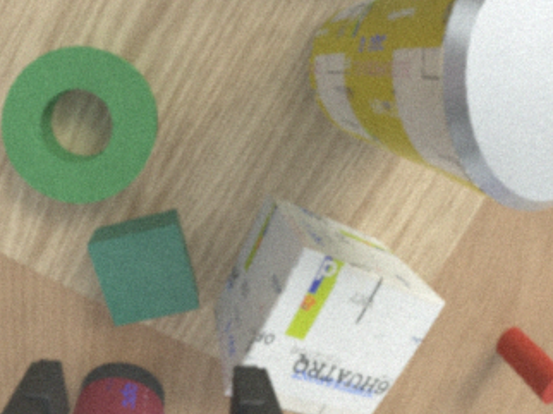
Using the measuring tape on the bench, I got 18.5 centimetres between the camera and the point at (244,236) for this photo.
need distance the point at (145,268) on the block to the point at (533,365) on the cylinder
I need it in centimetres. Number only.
19.6
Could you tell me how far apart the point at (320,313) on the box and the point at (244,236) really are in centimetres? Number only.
6
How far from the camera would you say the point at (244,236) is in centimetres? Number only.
18.5
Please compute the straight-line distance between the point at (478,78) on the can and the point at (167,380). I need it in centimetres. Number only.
18.3
